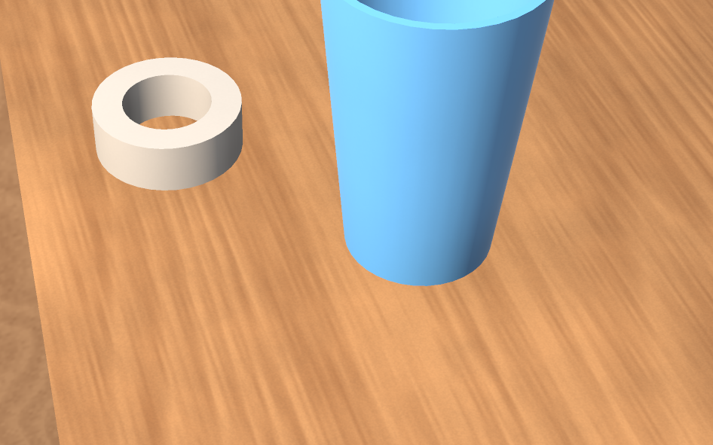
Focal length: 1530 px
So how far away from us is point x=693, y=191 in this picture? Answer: 0.548 m
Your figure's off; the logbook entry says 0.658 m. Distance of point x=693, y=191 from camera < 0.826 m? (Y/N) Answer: Y
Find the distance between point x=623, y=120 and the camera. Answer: 0.694 m
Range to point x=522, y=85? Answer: 0.551 m
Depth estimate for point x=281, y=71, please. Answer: 0.713 m
